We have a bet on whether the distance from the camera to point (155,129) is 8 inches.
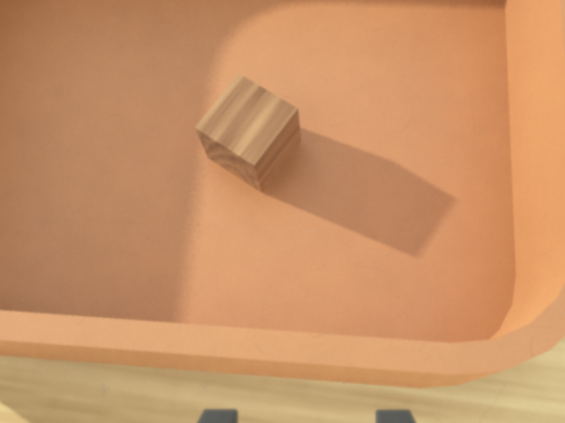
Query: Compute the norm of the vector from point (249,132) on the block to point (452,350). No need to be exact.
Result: ~4 inches
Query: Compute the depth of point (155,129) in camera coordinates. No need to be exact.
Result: ~9 inches
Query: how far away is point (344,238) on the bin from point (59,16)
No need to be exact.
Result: ~6 inches
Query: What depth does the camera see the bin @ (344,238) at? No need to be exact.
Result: ~9 inches
